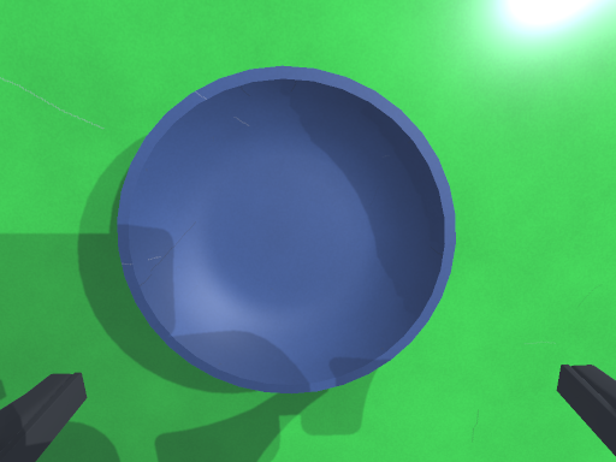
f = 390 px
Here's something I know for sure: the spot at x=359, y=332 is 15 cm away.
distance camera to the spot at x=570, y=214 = 15 cm
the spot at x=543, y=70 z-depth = 14 cm
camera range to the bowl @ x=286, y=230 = 15 cm
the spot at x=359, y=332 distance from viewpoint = 15 cm
